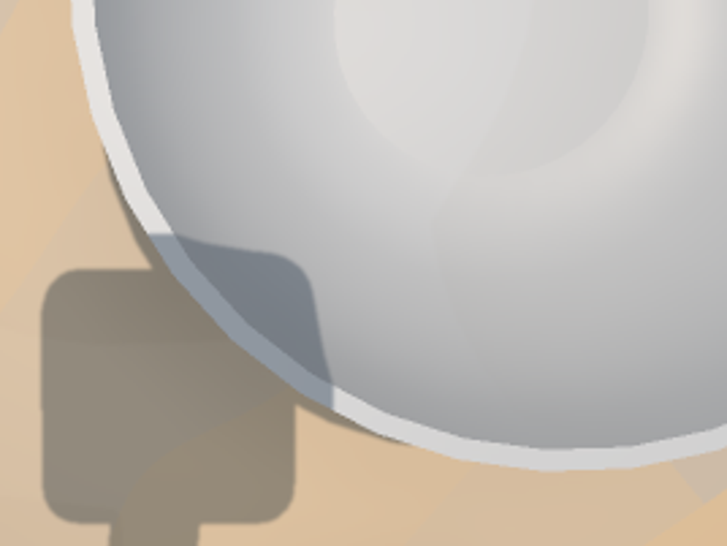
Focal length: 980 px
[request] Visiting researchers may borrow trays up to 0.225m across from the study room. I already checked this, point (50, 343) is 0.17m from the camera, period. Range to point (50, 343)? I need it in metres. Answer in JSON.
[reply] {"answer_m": 0.17}
